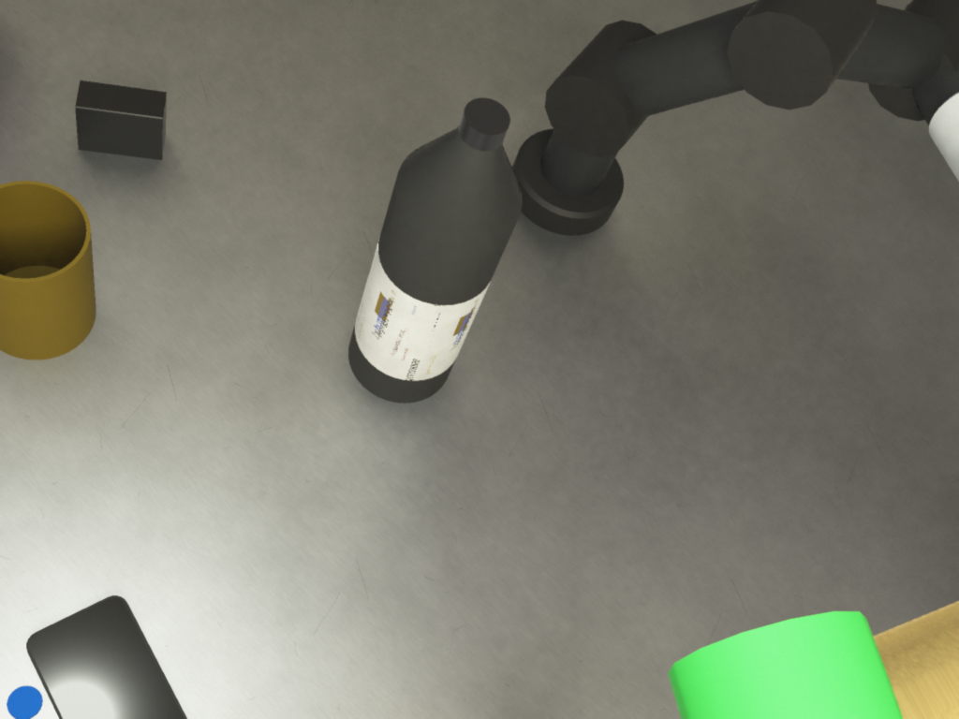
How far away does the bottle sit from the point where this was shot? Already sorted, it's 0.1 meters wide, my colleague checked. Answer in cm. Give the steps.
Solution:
Real size = 10.0 cm (given)
Endpoints: (381, 233), (496, 266)
Size in pixels = √((496 - 381)² + (266 - 233)²) = 120 px
Focal length ≈ 1220 px
Distance from the camera = focal length × real size / size in pixels = 1220 × 10.0 / 120 = 101.7 cm
